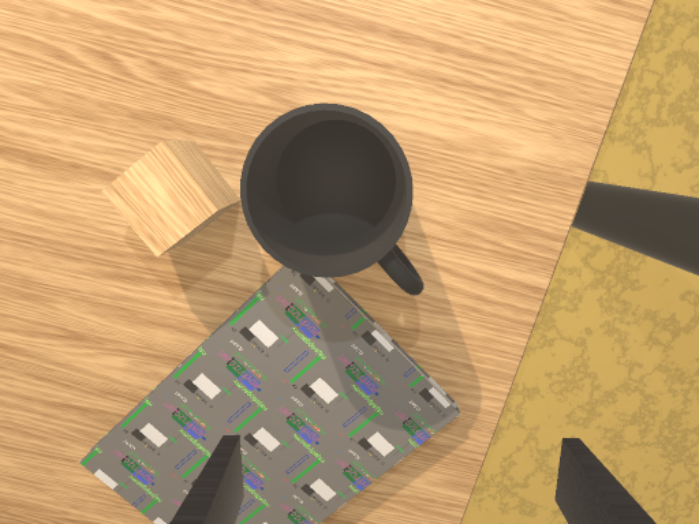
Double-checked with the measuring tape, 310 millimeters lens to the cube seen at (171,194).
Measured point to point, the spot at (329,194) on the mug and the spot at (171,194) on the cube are 118 millimeters apart.
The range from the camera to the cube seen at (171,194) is 310 millimeters.
